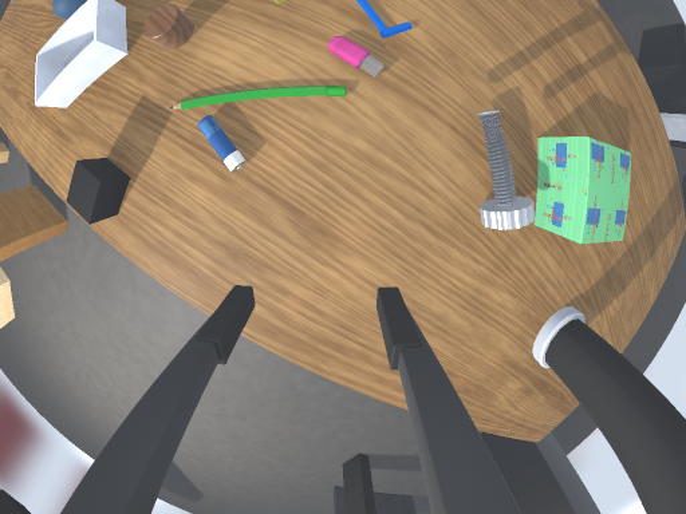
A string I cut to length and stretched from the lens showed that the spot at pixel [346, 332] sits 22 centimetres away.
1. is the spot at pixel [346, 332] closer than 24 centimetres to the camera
Yes
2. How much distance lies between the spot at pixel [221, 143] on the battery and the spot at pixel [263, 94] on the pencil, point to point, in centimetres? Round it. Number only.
4
